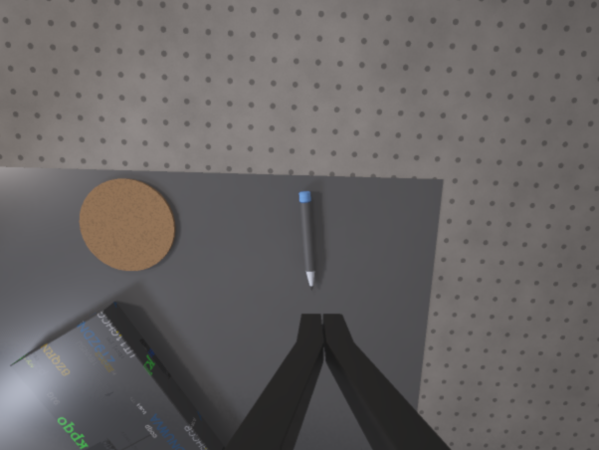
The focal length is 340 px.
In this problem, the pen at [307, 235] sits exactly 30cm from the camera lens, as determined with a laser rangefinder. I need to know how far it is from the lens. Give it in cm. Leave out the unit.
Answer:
30
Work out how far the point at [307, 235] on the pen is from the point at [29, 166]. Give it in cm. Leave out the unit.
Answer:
25.5
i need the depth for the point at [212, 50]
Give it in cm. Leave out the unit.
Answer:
27.9
